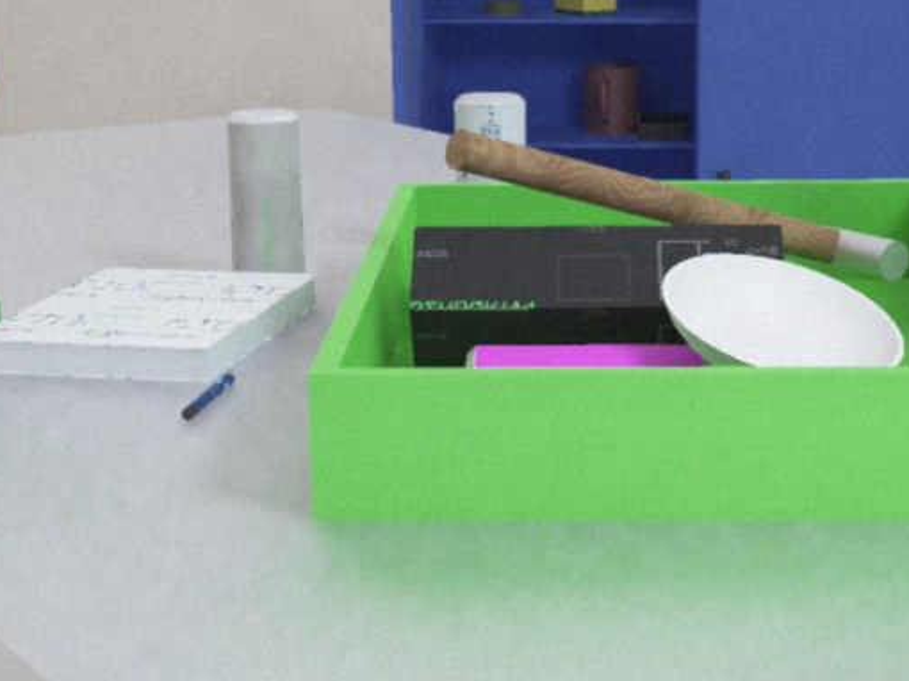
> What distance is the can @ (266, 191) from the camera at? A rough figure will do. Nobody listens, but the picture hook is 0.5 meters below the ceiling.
About 1.6 meters.
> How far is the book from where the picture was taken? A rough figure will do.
About 1.5 meters.
